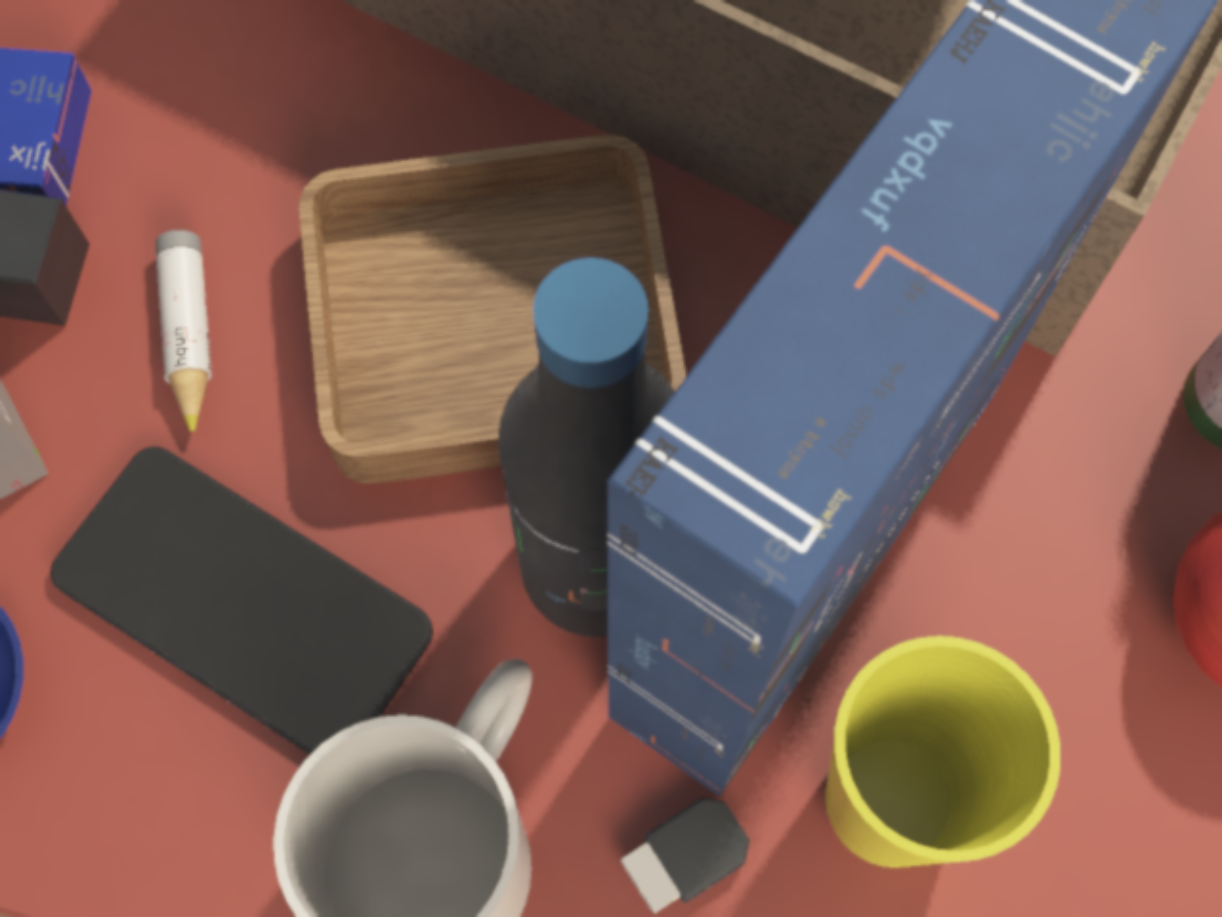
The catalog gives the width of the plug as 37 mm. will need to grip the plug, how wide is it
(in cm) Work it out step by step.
Actual size ≈ 3.7 cm, as given
So the width is 3.7 cm.
